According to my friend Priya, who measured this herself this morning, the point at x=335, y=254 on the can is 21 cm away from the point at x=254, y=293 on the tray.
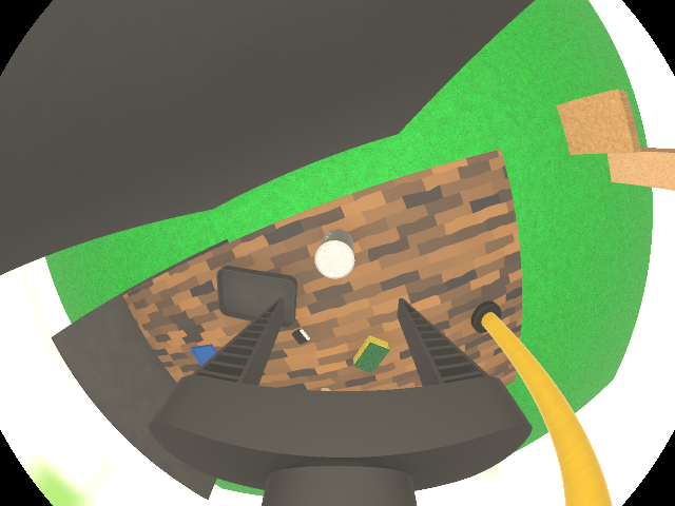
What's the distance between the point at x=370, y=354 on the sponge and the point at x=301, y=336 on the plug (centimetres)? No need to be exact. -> Approximately 14 cm
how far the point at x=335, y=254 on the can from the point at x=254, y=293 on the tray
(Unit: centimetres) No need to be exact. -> 21 cm
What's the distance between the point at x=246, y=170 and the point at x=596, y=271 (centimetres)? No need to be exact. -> Approximately 238 cm
